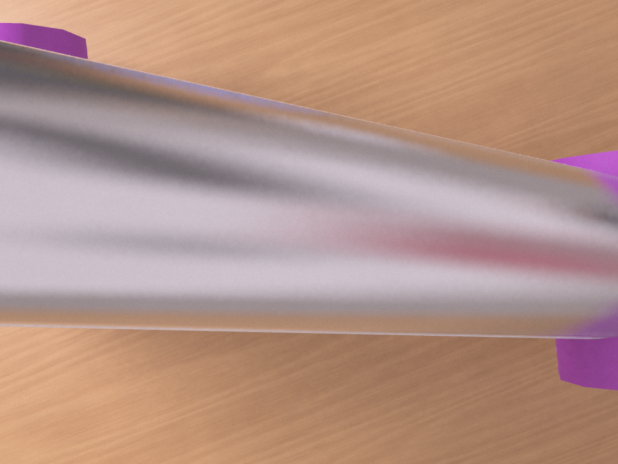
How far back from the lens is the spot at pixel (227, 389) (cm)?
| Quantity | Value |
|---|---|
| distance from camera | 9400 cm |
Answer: That 9400 cm doesn't fit this picture. I'd estimate 48.1 cm.
